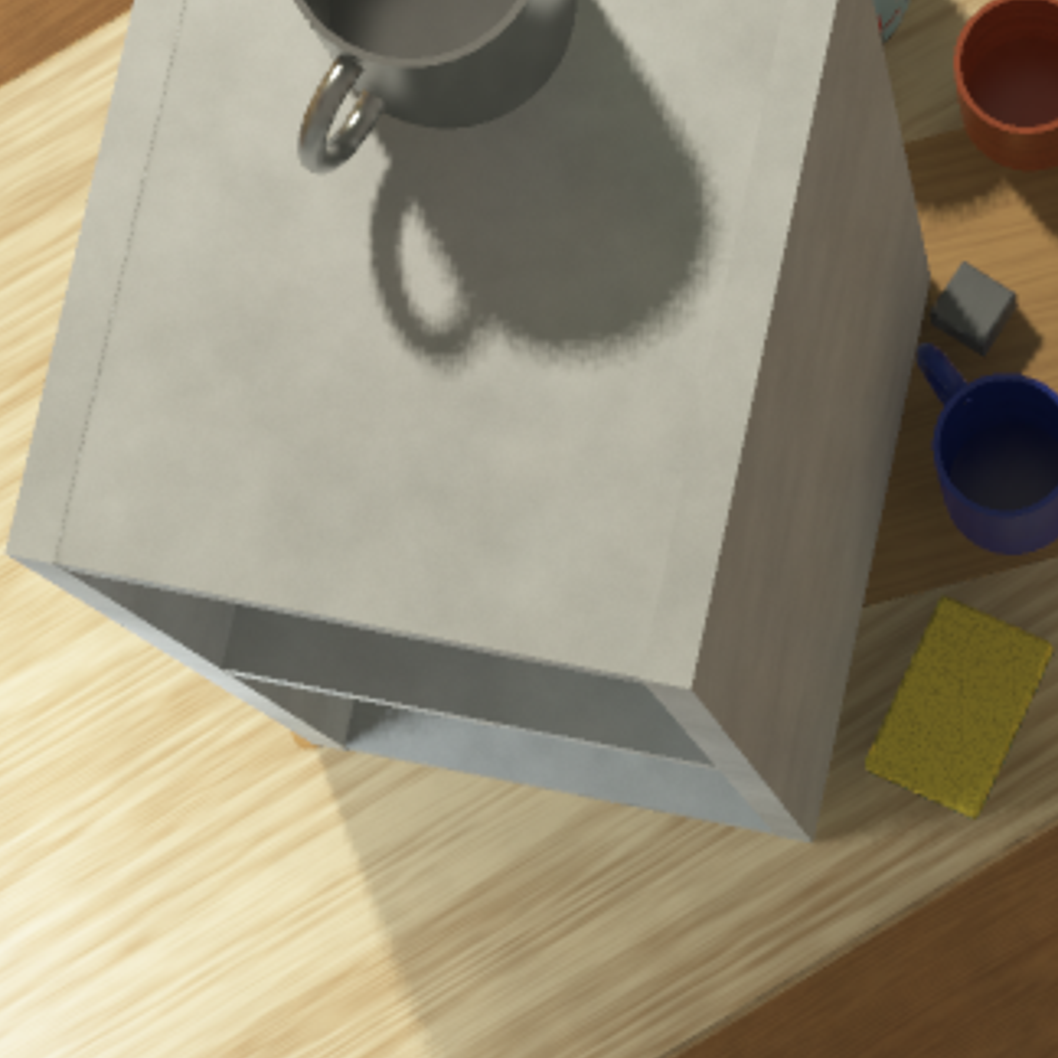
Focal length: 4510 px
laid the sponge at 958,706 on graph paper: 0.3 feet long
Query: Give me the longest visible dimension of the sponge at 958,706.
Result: You said it's 0.3 feet.
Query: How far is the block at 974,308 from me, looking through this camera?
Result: The camera is 7.2 feet from the block at 974,308.
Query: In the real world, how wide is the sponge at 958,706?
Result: 0.2 feet wide.
